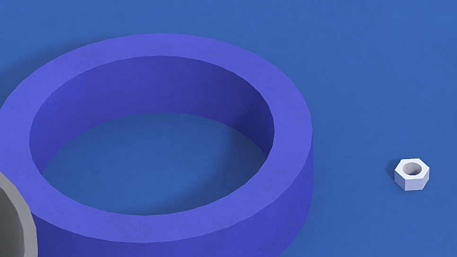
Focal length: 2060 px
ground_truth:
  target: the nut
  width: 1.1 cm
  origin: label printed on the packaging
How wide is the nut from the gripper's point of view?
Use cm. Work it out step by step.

Actual span = 1.1 cm (as stated)
There's nothing to calculate: the width is 1.1 cm.
